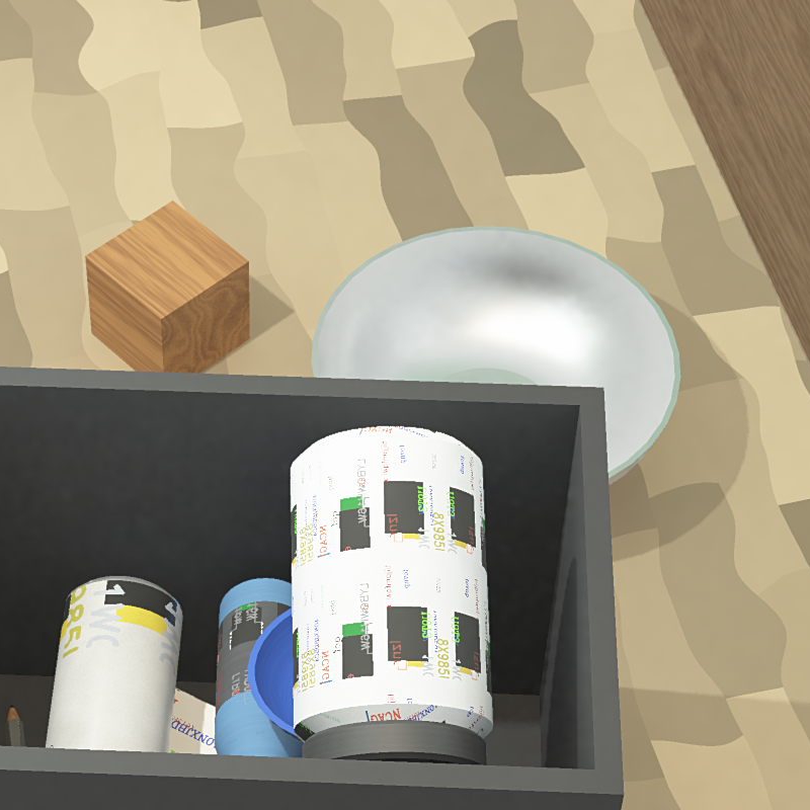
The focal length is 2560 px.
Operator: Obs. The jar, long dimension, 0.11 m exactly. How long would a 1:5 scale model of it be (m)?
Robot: 0.022 m.
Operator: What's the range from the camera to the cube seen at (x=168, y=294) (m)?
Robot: 1.094 m.
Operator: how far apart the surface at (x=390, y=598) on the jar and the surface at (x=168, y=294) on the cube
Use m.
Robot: 0.311 m.
